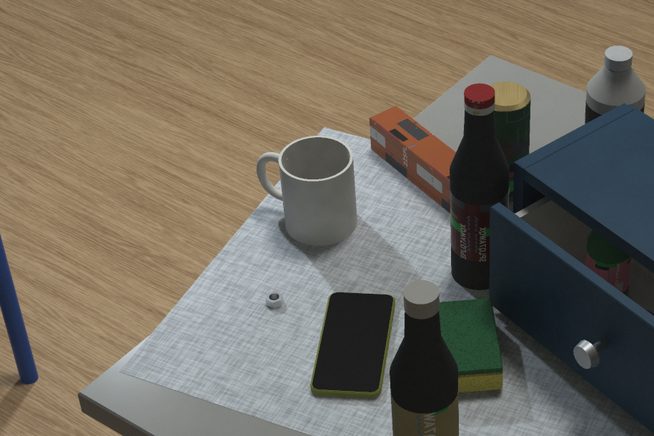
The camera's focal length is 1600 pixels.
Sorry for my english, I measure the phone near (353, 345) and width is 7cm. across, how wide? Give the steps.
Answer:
Actual size = 7.0 cm (your figure)
There's nothing to calculate: the width is 7.0 cm.
